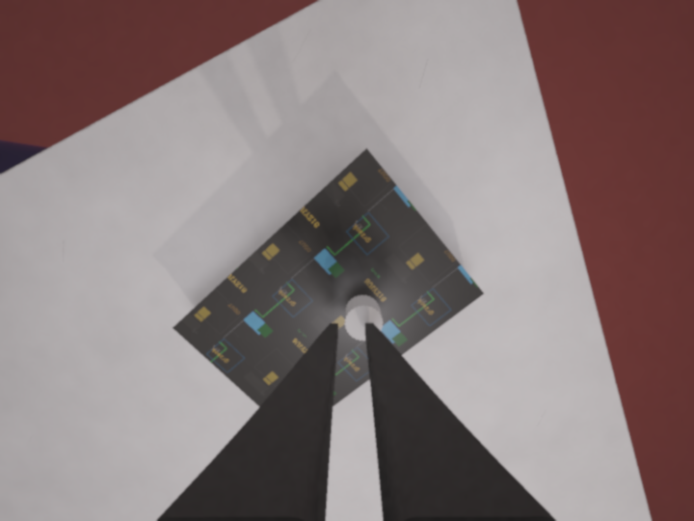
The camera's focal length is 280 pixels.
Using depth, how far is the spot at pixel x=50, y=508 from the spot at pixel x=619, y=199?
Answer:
It comes to 163.1 cm.
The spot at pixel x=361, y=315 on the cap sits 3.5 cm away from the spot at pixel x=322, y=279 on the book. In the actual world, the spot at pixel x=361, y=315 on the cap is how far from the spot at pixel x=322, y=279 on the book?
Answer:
It comes to 3.5 cm.
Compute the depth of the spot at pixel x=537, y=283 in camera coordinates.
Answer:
The camera is 20.5 cm from the spot at pixel x=537, y=283.
